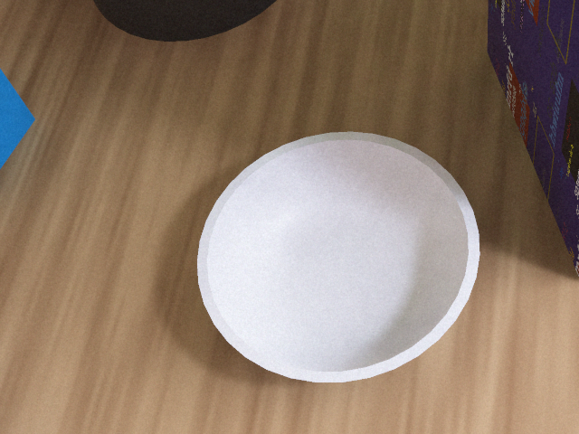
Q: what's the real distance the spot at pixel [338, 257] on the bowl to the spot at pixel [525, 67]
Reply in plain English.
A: Roughly 3.1 inches.
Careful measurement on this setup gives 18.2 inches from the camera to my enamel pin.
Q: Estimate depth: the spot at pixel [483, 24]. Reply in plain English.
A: Depth: 12.4 inches.
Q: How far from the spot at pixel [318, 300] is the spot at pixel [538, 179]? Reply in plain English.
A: About 3.1 inches, straight-line.
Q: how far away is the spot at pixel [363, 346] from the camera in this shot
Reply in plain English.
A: It's 10.1 inches away.
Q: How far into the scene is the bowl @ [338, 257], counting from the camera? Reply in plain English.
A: The depth is 10.7 inches.
